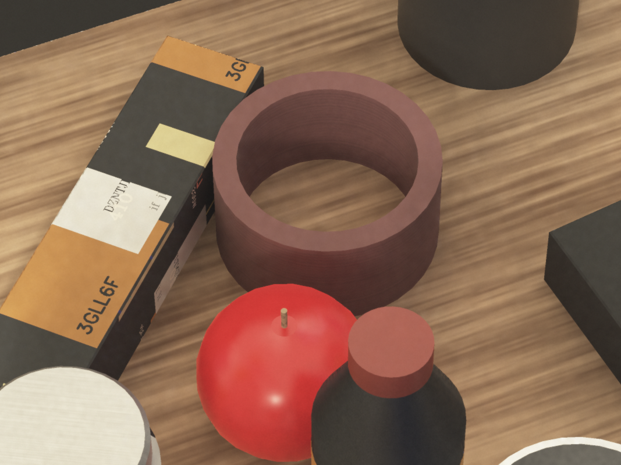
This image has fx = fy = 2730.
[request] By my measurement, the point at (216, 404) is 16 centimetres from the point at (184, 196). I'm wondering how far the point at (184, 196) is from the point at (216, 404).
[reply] 16 centimetres.
